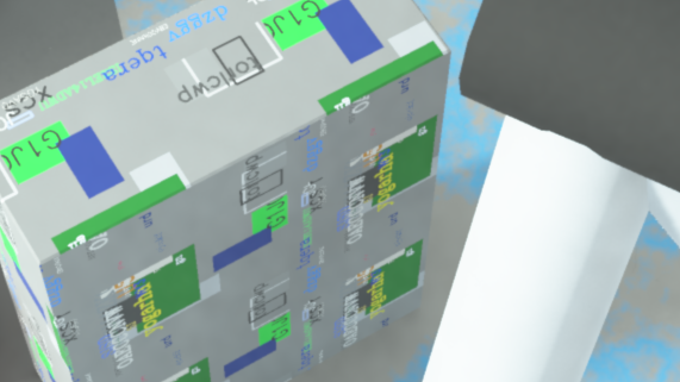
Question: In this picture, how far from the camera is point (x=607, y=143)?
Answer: 47.1 cm.

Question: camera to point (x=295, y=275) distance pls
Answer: 70.8 cm.

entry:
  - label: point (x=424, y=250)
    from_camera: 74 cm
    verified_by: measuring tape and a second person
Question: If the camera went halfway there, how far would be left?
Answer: 37 cm.

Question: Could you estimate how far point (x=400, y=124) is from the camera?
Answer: 63.6 cm.

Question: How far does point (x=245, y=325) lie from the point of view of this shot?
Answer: 70.1 cm.

